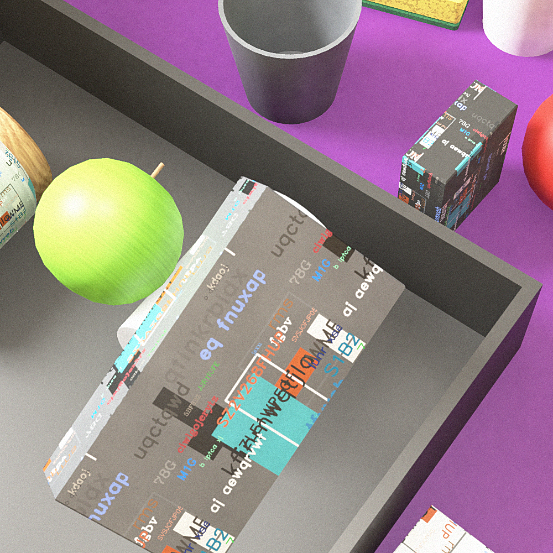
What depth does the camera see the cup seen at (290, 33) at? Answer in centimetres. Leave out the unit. 77.9
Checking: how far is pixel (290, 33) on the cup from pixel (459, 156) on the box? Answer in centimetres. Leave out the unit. 17.7
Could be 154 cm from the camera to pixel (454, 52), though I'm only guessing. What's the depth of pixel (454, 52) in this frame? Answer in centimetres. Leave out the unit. 79.2
